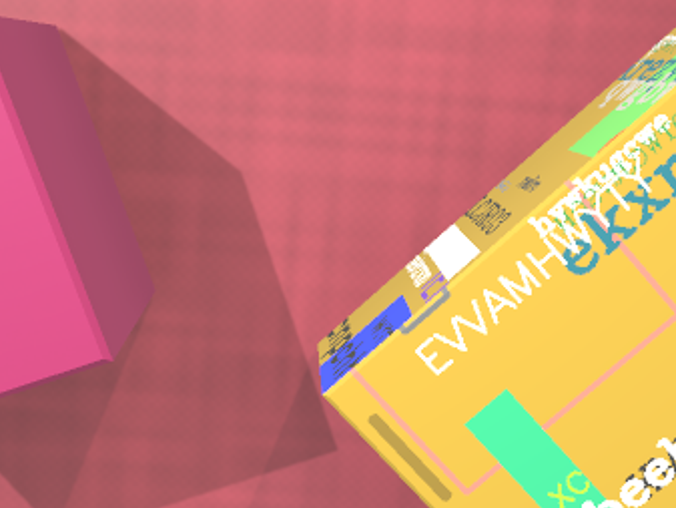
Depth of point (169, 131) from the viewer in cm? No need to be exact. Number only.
22
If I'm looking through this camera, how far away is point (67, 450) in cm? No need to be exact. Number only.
24
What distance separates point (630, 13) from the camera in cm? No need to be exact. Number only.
22
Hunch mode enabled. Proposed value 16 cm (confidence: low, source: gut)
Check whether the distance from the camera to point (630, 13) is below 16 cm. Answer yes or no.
No.
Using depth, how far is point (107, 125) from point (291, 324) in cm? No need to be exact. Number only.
6
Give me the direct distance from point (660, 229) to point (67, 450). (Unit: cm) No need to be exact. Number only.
13
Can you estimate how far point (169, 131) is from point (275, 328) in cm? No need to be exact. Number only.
5
